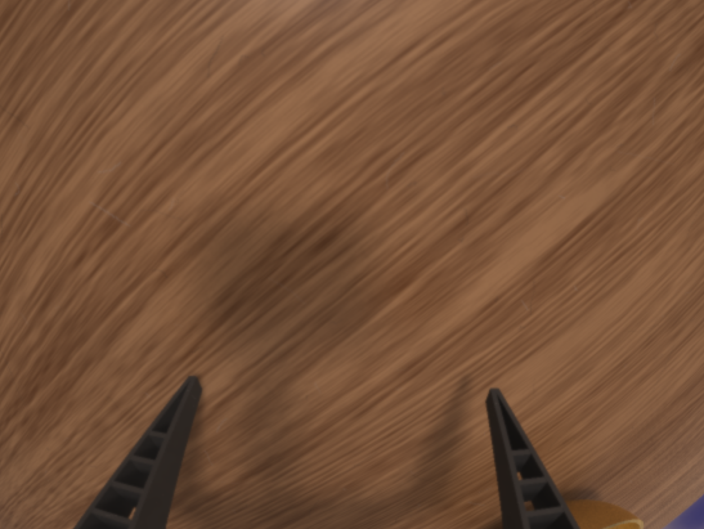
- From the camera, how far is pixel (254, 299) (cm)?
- 12.9 cm
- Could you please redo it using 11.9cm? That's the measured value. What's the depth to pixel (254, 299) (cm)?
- 11.9 cm
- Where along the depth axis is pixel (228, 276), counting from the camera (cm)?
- 11.5 cm
